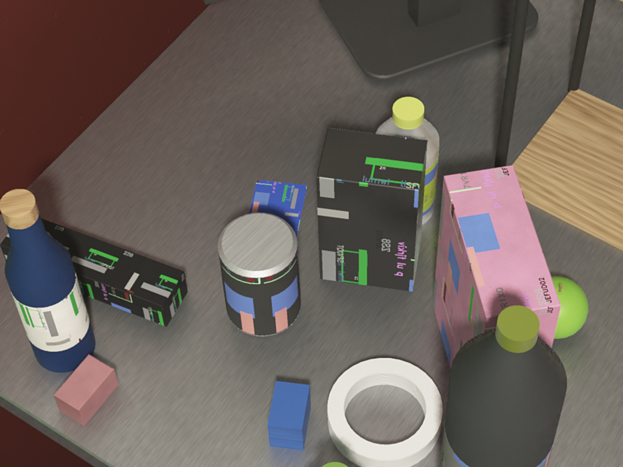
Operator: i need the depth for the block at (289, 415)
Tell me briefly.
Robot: Looks like 48.4 inches.
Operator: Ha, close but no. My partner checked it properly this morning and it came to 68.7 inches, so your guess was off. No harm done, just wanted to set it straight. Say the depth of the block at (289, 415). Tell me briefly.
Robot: That's given as 68.7 inches.
